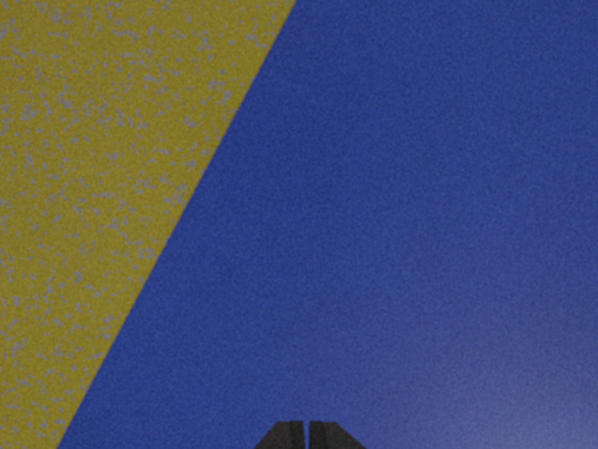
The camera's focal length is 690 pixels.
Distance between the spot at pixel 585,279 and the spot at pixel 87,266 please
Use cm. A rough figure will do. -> roughly 14 cm
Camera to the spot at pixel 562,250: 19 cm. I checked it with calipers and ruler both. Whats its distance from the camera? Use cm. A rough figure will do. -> Depth: 19 cm.
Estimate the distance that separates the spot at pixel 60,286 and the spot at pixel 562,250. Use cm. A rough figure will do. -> Straight line: 14 cm.
